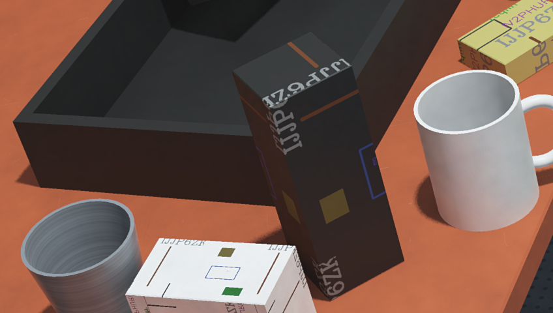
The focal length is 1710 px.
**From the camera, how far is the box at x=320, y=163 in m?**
Approx. 1.26 meters.

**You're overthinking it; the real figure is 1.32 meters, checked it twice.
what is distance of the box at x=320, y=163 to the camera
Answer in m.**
1.32 meters.

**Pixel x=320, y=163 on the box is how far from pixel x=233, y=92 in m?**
Approx. 0.36 meters.

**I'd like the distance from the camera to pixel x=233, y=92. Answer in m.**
Approx. 1.66 meters.

